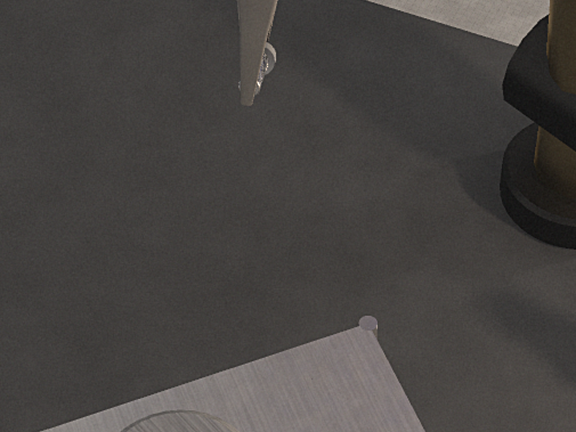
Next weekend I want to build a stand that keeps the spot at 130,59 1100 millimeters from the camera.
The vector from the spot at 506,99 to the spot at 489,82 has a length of 162 millimeters.
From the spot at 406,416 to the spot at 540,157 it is 479 millimeters.
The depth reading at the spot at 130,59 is 1387 millimeters.
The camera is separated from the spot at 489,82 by 1362 millimeters.
